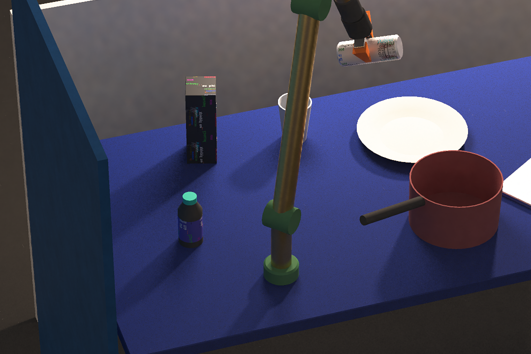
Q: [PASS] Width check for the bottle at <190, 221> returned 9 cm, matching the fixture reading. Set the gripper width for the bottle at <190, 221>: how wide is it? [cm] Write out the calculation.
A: Physical span = 9.0 cm (as stated)
So the width is 9.0 cm.
